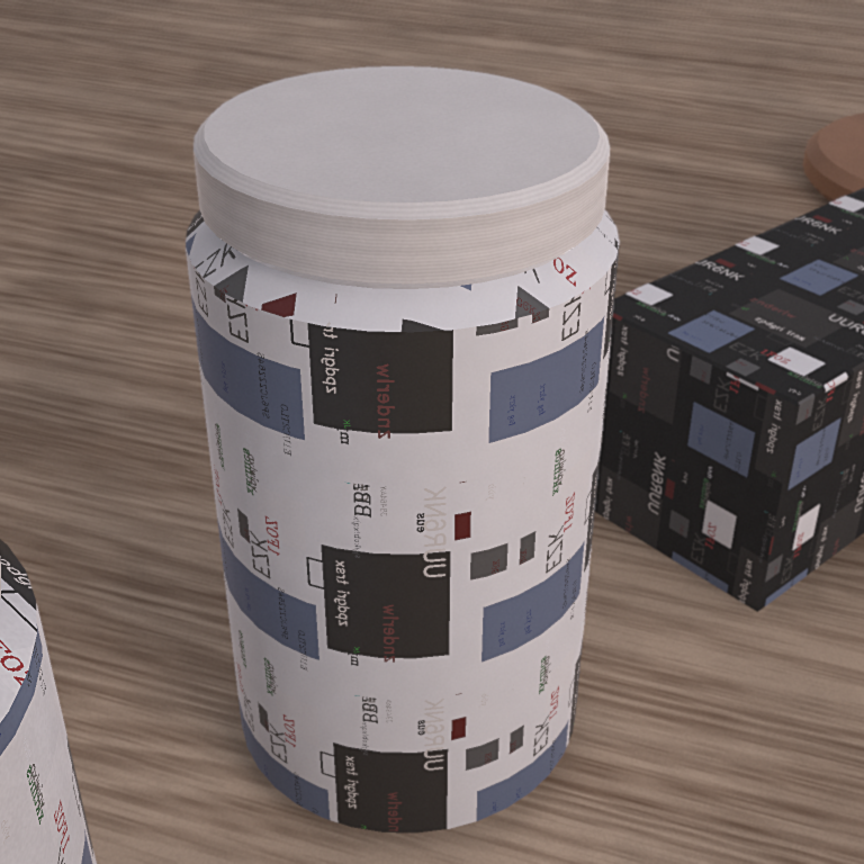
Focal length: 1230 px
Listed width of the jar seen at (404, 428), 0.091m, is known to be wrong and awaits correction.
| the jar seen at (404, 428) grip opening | 0.076m |
